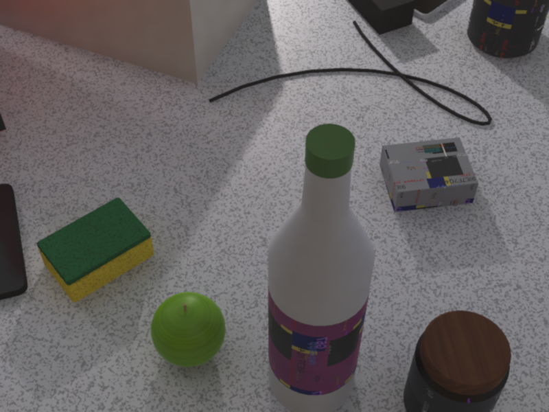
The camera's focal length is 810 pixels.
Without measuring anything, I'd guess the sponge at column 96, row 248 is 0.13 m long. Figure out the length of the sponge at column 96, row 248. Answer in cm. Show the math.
Depth ≈ 77.5 cm
Opposite edges: (52, 274), (140, 221)
Apparent size = sqrt((140 - 52)^2 + (274 - 221)^2) = 103 px
Real size = depth * apparent size / focal length = 77.5 * 103 / 810 = 9.9 cm
